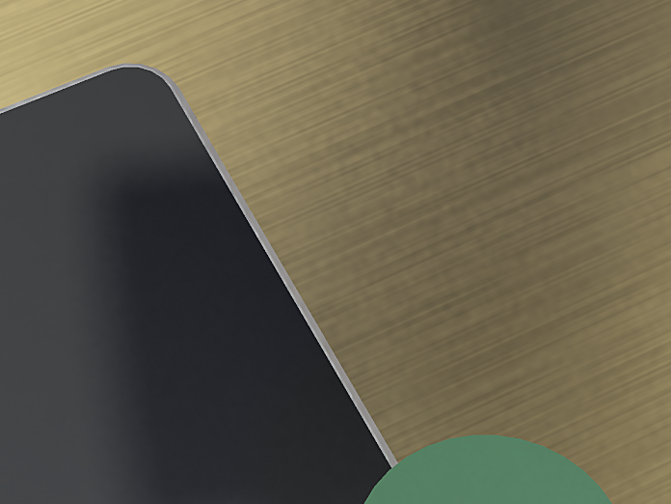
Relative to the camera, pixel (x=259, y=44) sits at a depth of 0.71 metres.
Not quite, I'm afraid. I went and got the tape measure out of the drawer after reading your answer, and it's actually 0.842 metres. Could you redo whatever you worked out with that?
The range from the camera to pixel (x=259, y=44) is 0.842 metres.
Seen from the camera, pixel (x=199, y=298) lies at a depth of 0.794 metres.
